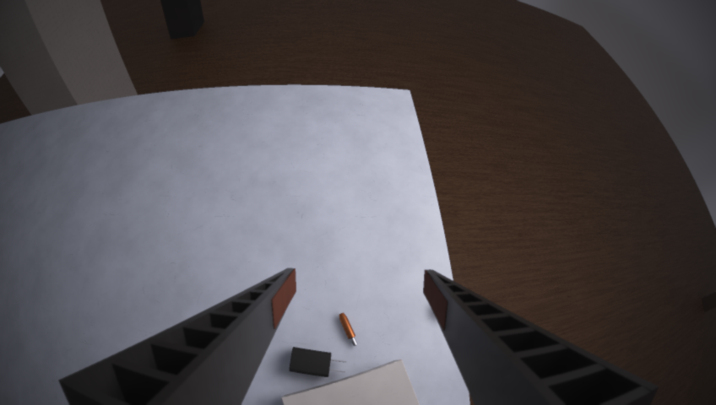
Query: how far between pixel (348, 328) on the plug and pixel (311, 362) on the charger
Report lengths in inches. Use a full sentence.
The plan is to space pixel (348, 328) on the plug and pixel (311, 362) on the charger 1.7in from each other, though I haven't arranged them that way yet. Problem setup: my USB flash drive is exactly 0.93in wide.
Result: The vector from pixel (348, 328) on the plug to pixel (311, 362) on the charger has a length of 2.5in.
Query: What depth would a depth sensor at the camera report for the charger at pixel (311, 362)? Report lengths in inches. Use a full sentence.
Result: The charger at pixel (311, 362) has a depth from the camera of 12.6in.
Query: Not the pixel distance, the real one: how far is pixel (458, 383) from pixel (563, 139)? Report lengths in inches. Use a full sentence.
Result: The direct distance between pixel (458, 383) and pixel (563, 139) works out to 90.7in.
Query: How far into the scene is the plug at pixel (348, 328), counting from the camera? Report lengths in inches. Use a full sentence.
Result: Relative to the camera, the plug at pixel (348, 328) sits at a depth of 14in.
